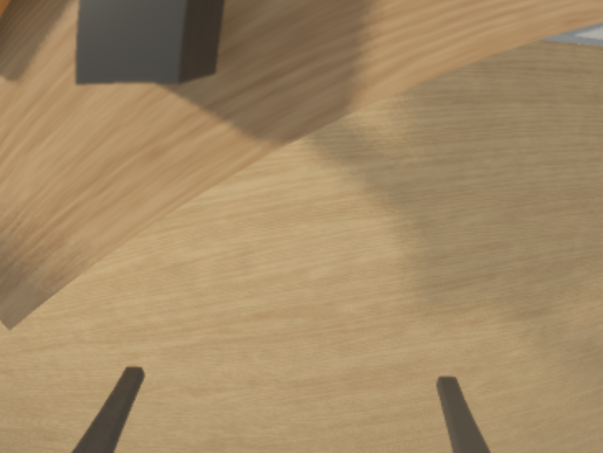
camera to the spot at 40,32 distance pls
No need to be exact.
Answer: Estimated at 8 cm.
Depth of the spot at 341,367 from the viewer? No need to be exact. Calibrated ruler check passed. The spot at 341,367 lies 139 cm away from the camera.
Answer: It's 139 cm away.
